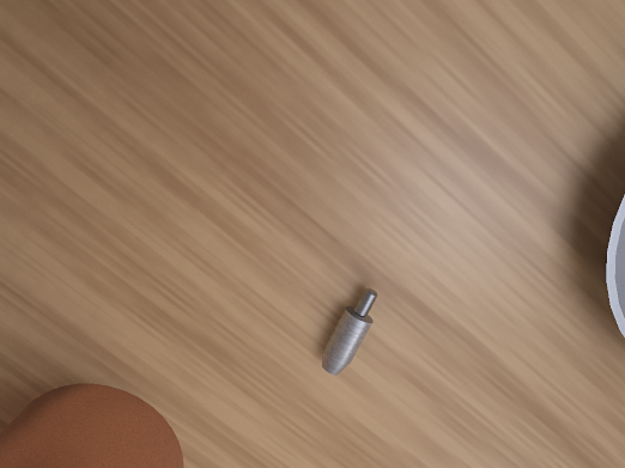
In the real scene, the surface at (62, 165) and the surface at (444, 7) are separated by 0.15 m, point to point.
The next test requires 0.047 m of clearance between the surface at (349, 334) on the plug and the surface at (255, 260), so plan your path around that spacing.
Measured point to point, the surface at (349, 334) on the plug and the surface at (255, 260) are 0.046 m apart.
